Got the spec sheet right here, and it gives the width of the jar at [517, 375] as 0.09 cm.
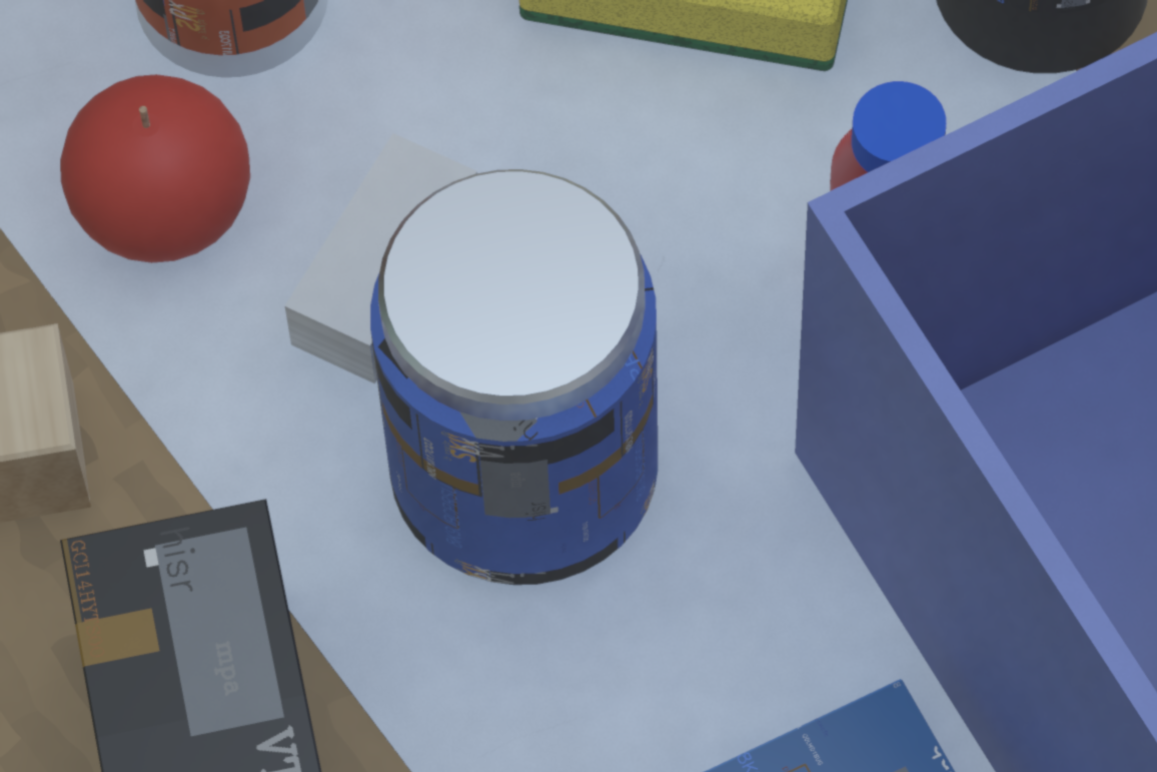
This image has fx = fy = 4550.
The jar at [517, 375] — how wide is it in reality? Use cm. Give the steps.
0.09 cm can't be right, so I'll go by the picture.
Depth ~ 140.5 cm
Opposite edges: (377, 379), (656, 374)
Size in pixels = sqrt((656 - 377)**2 + (379 - 374)**2) = 279 px
True size = depth * size in pixels / focal length = 140.5 * 279 / 4550 = 8.6 cm
